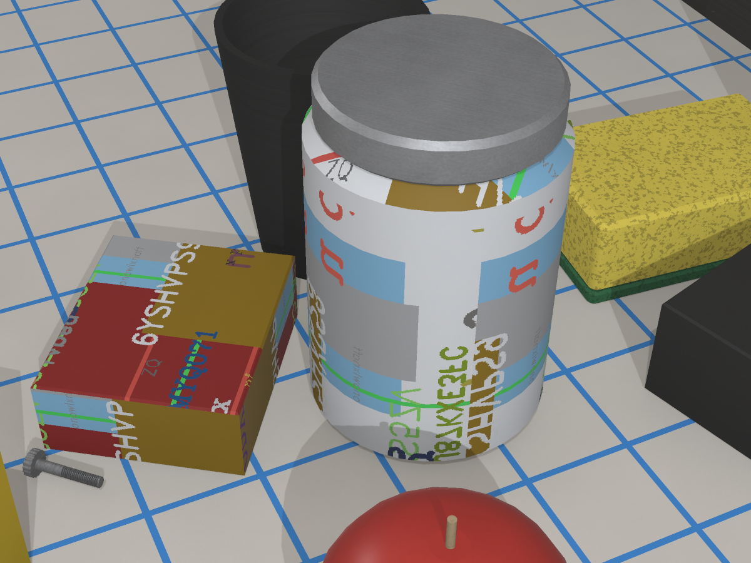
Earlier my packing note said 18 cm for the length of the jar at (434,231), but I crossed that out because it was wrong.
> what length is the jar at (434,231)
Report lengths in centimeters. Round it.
Probably 15 cm.
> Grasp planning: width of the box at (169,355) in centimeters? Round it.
About 8 cm.
